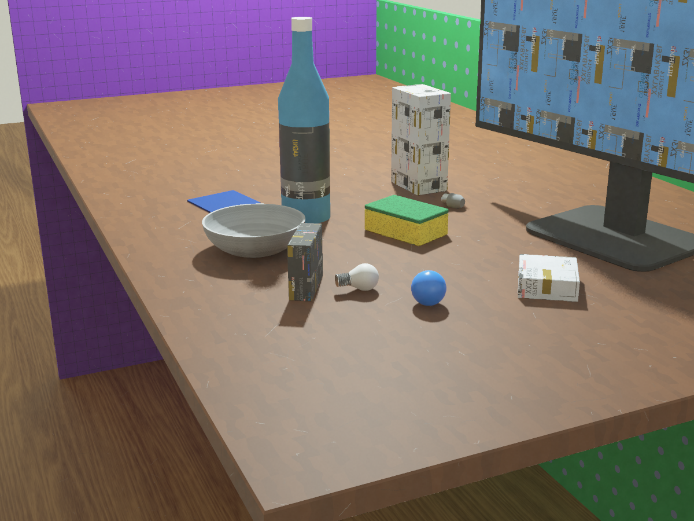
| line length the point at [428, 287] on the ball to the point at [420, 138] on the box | 0.46 m. |
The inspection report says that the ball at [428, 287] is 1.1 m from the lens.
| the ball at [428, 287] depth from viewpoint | 1.1 m. |
